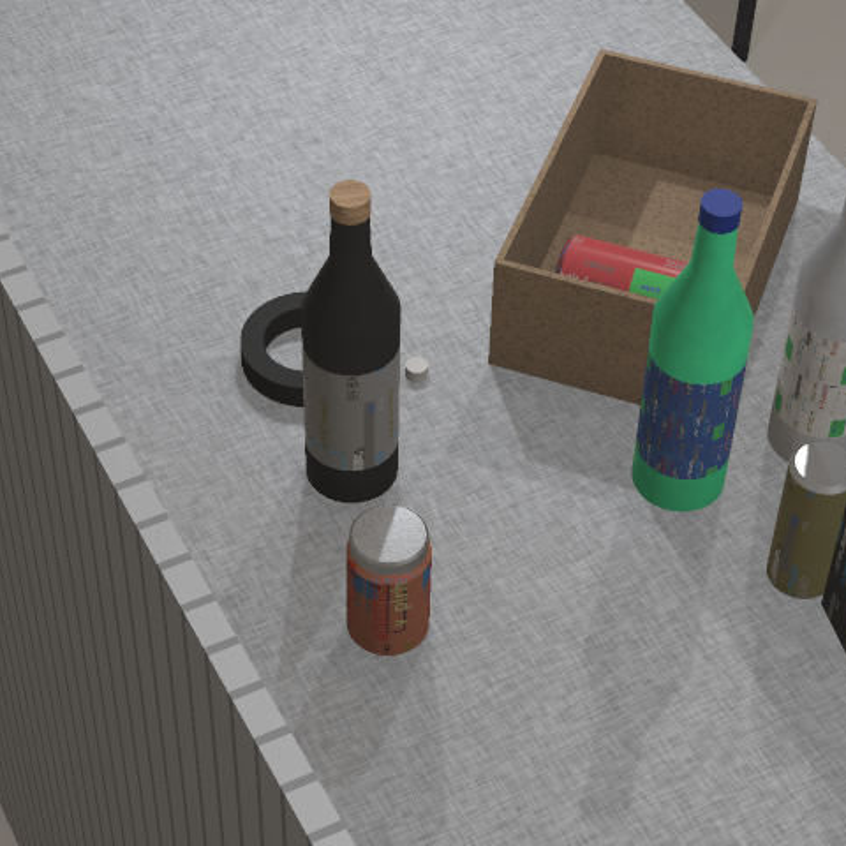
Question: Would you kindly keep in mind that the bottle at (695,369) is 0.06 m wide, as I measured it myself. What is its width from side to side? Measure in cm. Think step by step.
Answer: Real span = 6.0 cm (from the question)
Answer: 6.0 cm
